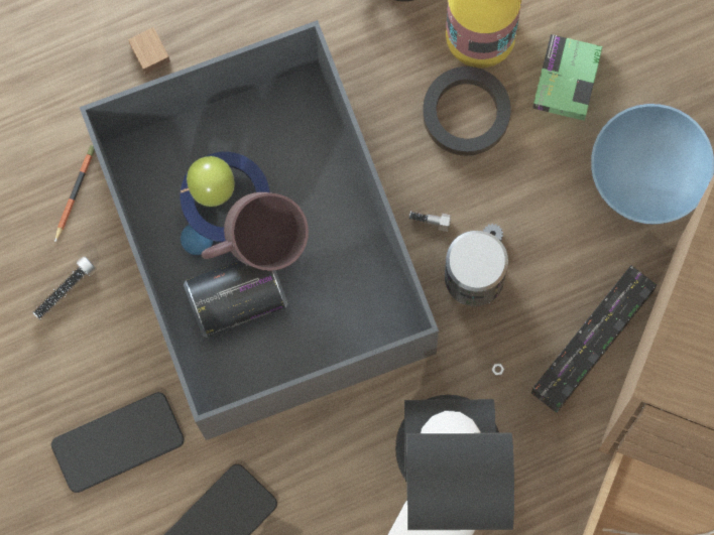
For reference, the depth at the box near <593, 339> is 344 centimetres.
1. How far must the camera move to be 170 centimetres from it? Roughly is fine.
174 centimetres
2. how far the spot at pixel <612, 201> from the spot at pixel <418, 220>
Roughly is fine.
26 centimetres
